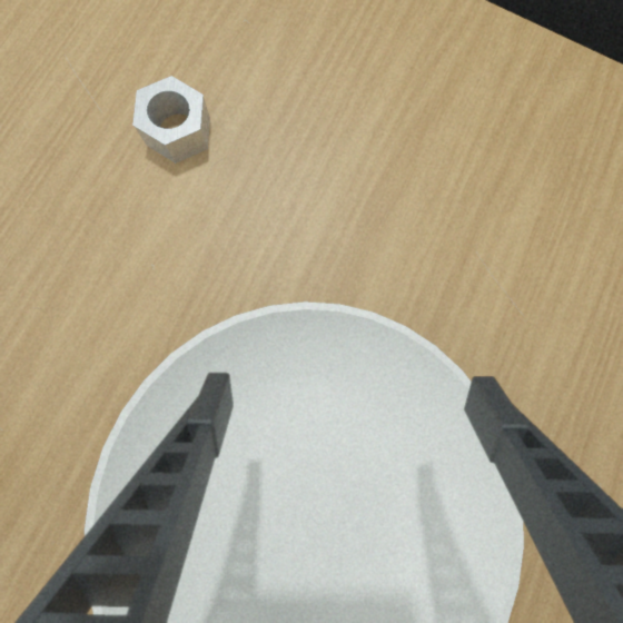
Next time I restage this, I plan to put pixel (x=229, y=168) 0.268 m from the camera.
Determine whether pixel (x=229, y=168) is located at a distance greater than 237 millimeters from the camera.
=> no
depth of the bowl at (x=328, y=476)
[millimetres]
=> 169 millimeters
